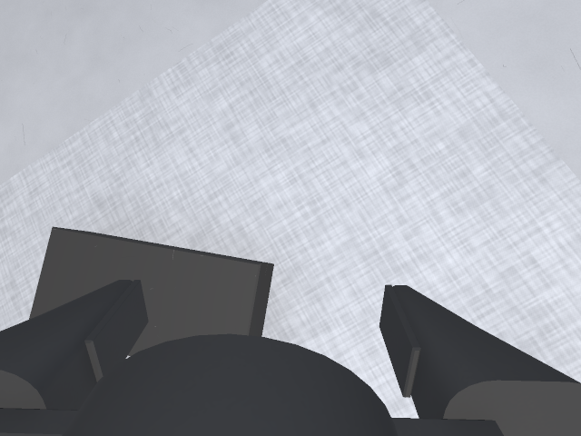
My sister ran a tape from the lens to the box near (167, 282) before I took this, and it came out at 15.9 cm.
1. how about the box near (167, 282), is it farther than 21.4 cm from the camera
No
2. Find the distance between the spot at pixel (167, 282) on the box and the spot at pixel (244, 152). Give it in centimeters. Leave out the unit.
8.3
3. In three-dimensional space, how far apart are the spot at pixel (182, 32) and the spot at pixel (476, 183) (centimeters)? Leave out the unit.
19.9
